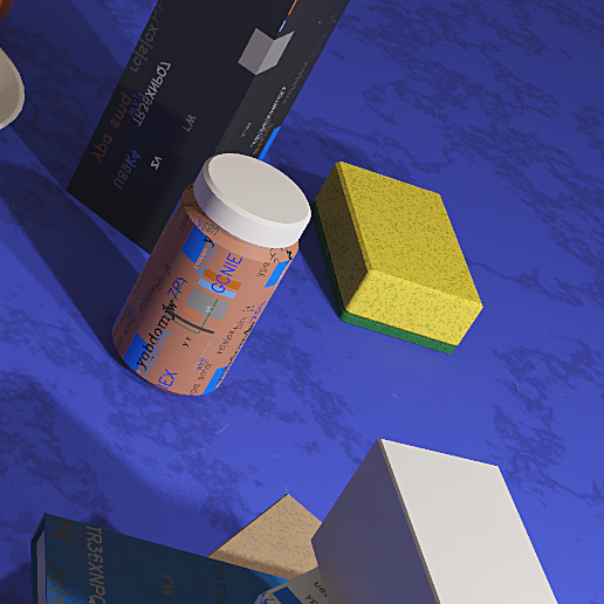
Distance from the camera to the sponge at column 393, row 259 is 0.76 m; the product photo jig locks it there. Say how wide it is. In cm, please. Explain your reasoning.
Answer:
Distance from the camera = 76.0 cm (your figure)
Edge pixels: (316, 233), (473, 284)
Apparent size = sqrt((473 - 316)^2 + (284 - 233)^2) = 165 px
Focal length: about 1710 px
Actual size = distance from the camera * apparent size / focal length = 76.0 * 165 / 1710 = 7.3 cm
